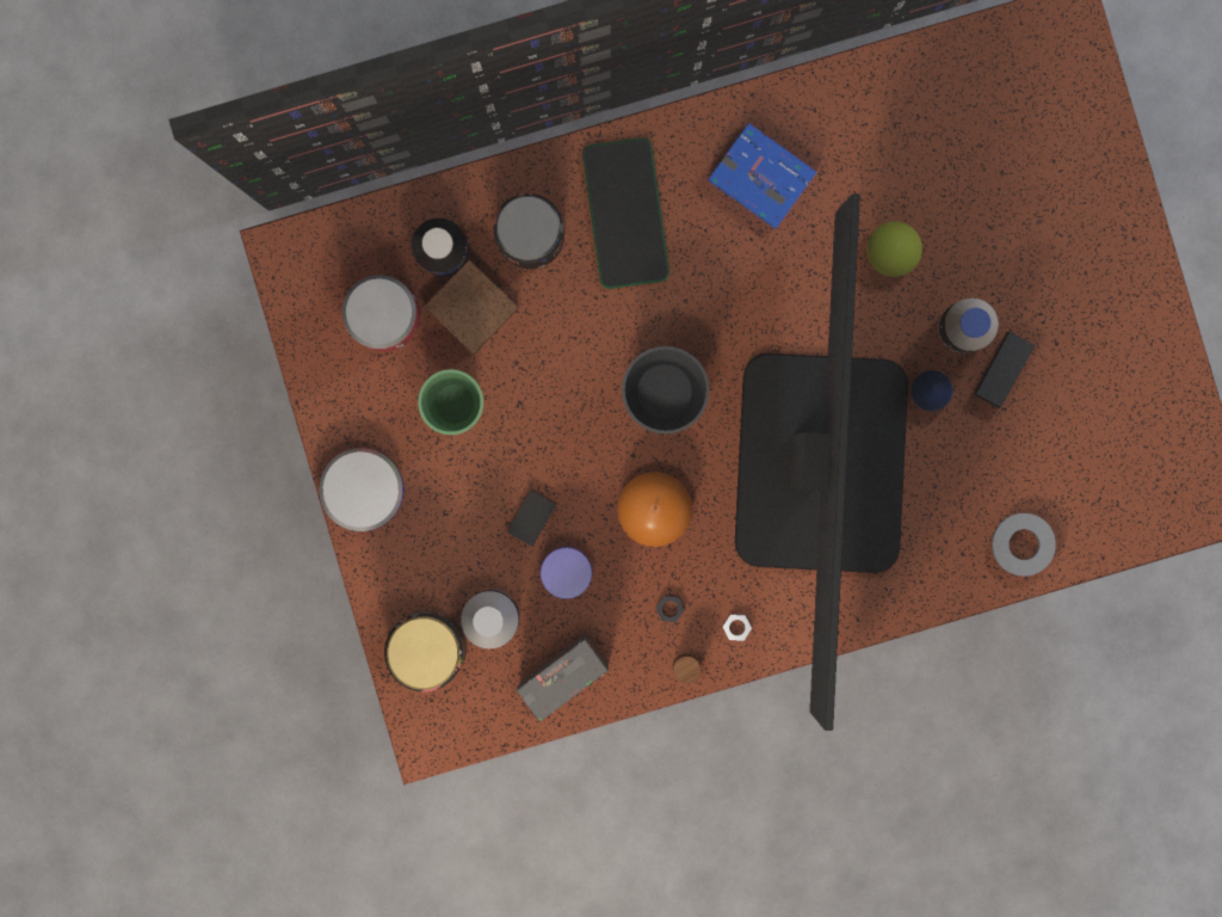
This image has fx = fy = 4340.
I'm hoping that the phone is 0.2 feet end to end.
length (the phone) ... 0.5 feet
